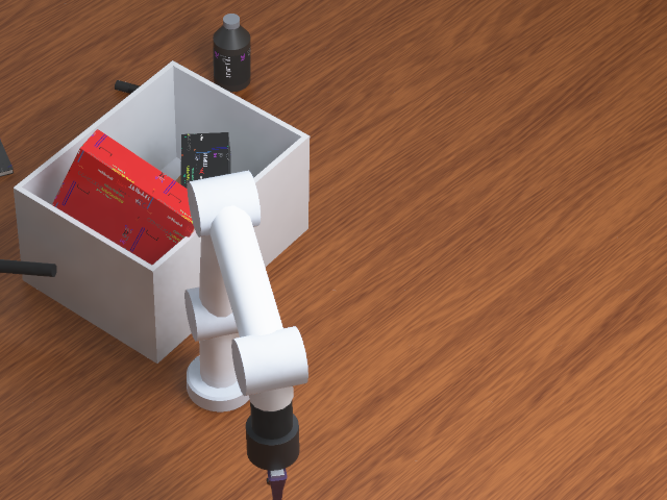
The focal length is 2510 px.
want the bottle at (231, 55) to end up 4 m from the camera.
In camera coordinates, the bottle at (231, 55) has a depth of 4.5 m.
